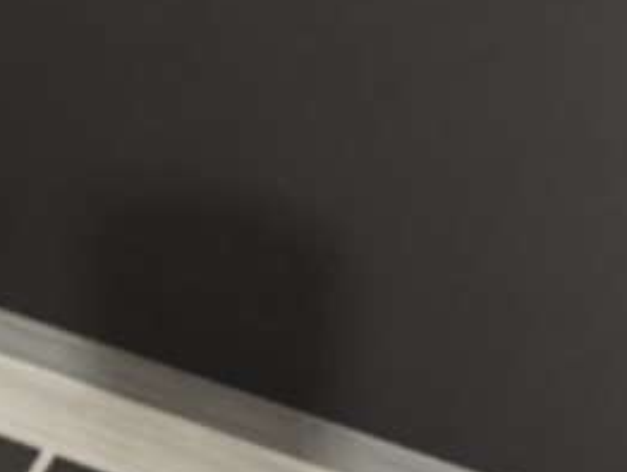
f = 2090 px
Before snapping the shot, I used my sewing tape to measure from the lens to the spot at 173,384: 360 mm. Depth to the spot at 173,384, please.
360 mm

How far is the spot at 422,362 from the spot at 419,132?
38 mm

